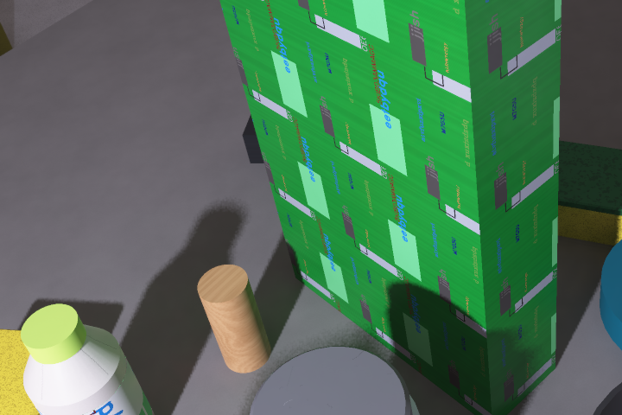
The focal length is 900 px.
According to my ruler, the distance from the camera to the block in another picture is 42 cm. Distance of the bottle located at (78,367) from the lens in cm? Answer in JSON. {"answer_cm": 47.1}
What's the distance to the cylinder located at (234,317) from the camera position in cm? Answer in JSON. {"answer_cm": 53.2}
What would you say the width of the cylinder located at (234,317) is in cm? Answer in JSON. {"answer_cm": 3}
